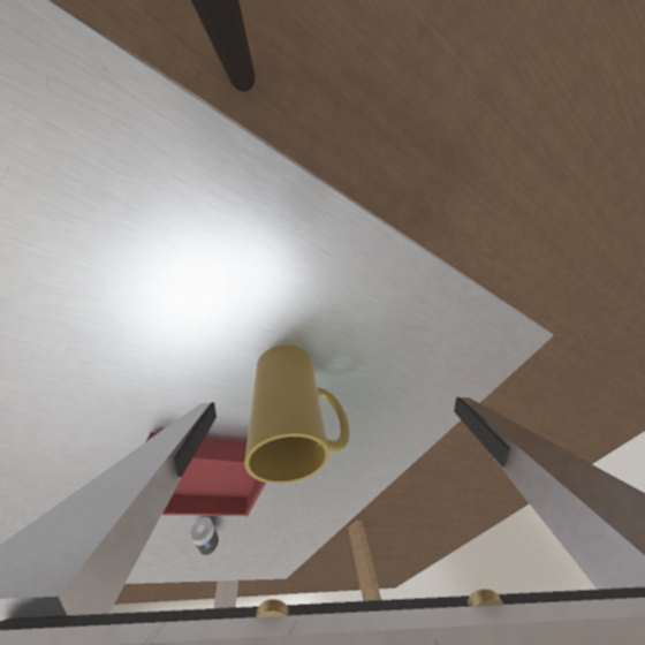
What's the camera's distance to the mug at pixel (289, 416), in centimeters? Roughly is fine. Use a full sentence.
The mug at pixel (289, 416) has a depth from the camera of 19cm.

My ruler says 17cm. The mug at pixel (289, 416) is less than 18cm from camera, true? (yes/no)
yes

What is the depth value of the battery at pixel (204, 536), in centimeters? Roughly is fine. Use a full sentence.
Measured from the camera, the battery at pixel (204, 536) is 36cm away.

